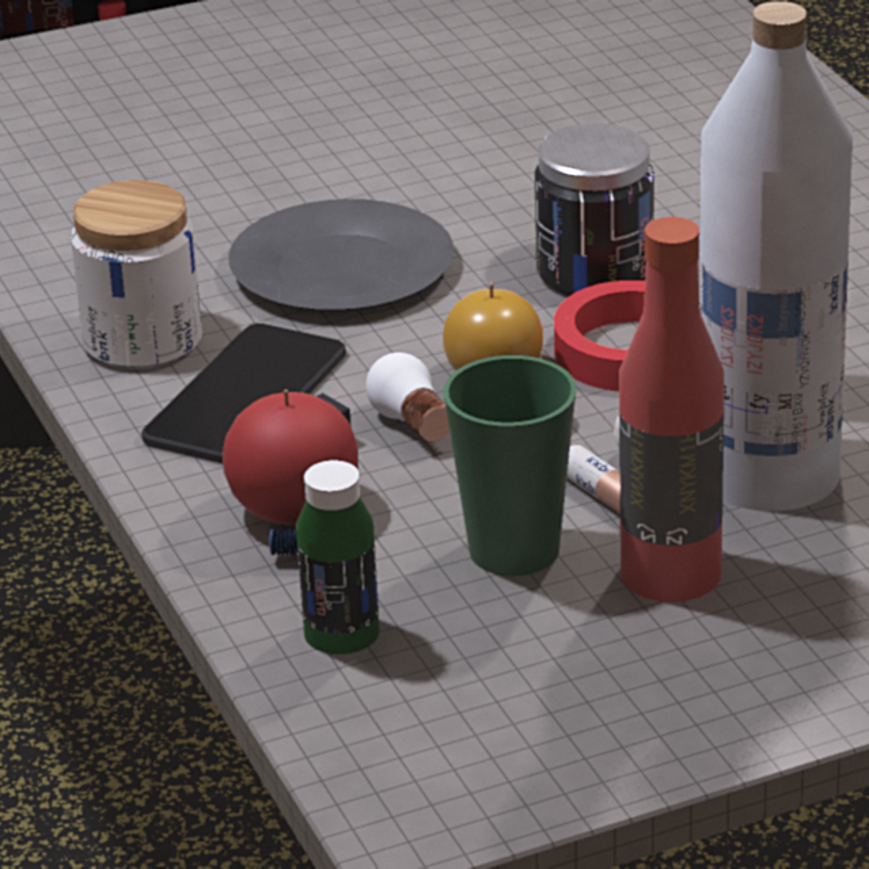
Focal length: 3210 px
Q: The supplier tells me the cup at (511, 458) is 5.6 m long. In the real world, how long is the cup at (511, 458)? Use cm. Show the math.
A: 5.6 m can't be right, so I'll go by the picture.
Depth ≈ 188.9 cm
Endpoints: (504, 356), (538, 571)
Apparent size = sqrt((538 - 504)^2 + (571 - 356)^2) = 218 px
Real size = depth * apparent size / focal length = 188.9 * 218 / 3210 = 12.8 cm
